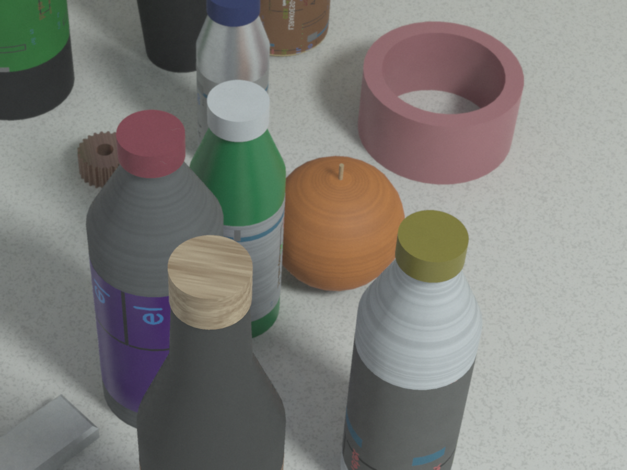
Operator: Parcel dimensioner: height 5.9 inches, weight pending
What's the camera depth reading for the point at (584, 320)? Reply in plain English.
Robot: Relative to the camera, the point at (584, 320) sits at a depth of 30.9 inches.
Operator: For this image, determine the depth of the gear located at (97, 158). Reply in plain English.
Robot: Measured from the camera, the gear located at (97, 158) is 32.6 inches away.
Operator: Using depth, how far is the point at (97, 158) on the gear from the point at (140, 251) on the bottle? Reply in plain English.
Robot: Between the point at (97, 158) on the gear and the point at (140, 251) on the bottle, the distance is 8.6 inches.
